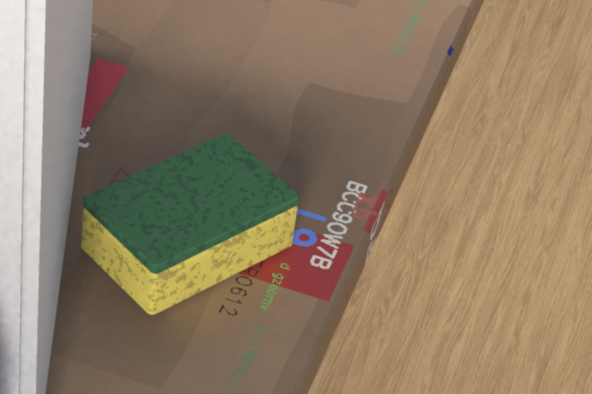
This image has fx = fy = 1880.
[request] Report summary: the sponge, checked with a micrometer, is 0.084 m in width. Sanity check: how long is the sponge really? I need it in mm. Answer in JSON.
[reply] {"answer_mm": 125}
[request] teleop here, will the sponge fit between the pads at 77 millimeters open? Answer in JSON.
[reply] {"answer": false}
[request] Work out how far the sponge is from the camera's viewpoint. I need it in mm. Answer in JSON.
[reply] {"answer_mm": 1149}
